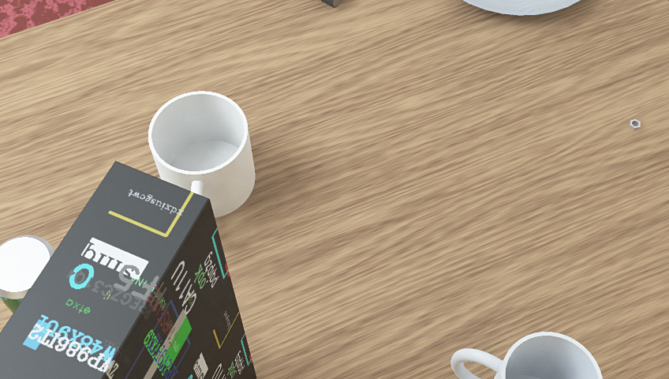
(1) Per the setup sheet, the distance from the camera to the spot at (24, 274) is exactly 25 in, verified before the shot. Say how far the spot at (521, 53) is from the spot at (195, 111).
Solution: Approx. 13.6 in.
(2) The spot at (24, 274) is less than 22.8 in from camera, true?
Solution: Nope.
